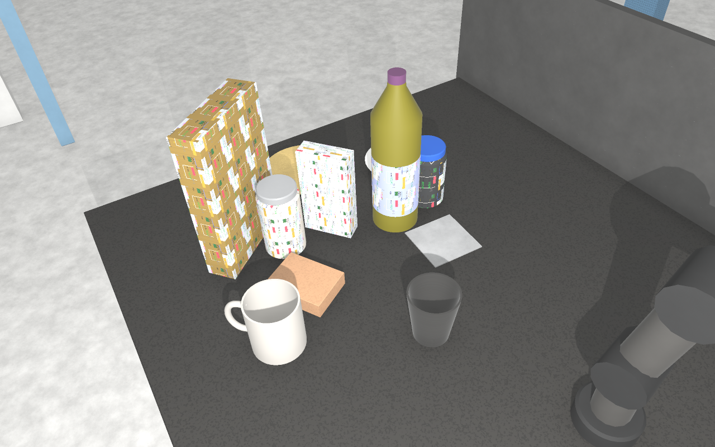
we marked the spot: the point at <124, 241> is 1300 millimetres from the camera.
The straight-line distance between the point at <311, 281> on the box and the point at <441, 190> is 396 millimetres.
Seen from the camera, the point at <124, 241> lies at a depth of 1300 millimetres.
